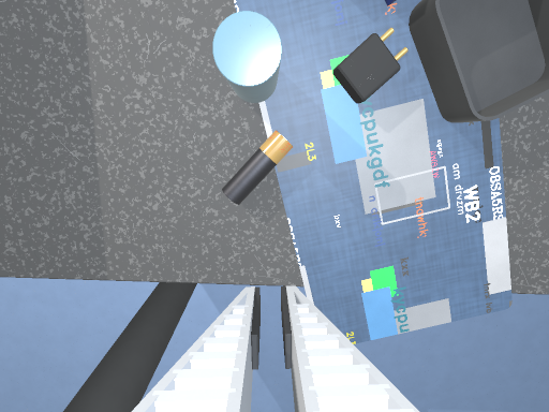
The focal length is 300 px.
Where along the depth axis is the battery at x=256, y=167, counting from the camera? ~25.1 cm.
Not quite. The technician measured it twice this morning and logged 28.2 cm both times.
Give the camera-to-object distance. 28.2 cm.
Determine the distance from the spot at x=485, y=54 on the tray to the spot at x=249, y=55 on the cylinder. ~23.9 cm.
